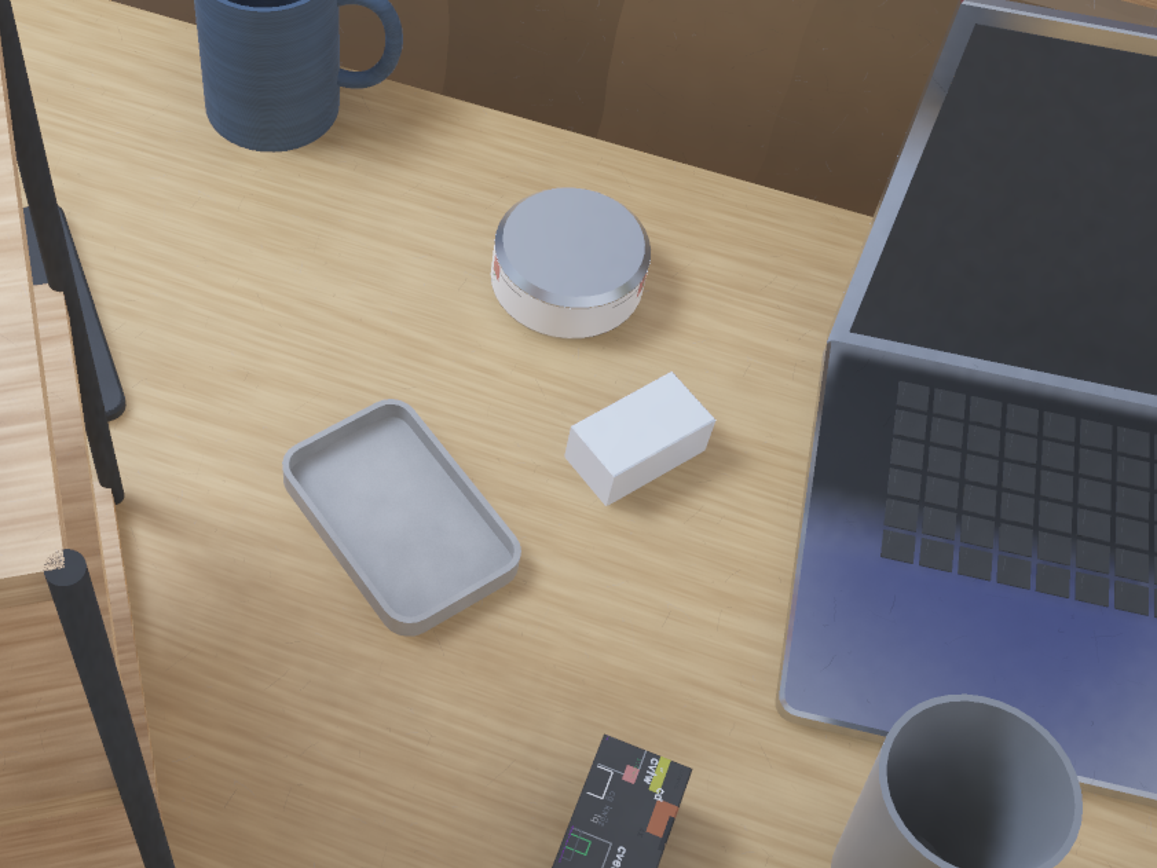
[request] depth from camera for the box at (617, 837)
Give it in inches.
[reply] 26.4
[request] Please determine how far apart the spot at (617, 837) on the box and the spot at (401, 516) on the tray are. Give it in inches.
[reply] 8.1
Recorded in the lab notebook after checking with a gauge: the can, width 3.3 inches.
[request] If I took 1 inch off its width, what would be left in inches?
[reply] 2.3
